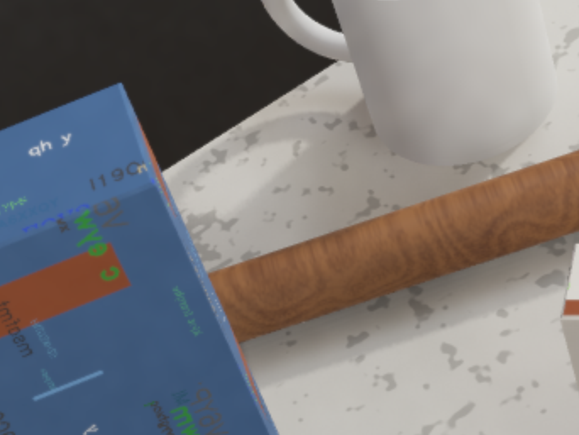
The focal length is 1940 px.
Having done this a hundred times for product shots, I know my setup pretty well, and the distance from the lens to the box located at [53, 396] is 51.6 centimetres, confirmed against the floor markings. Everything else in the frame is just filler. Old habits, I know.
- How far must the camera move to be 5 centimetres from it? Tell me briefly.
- That comes to 46.6 centimetres.
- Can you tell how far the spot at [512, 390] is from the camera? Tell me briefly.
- The camera is 65.3 centimetres from the spot at [512, 390].
